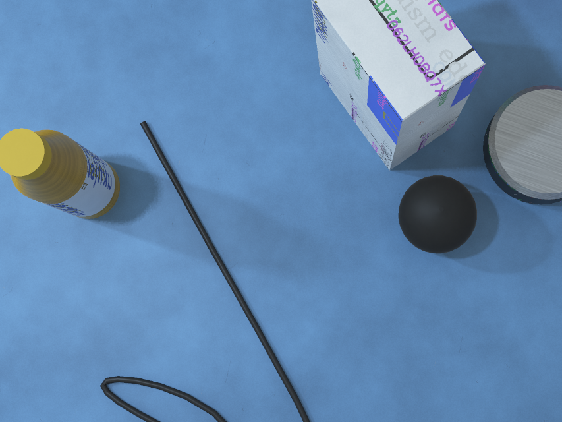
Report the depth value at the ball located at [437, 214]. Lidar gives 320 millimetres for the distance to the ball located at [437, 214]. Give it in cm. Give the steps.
Depth ~ 32.0 cm (from the question)
So the depth is 32.0 cm.
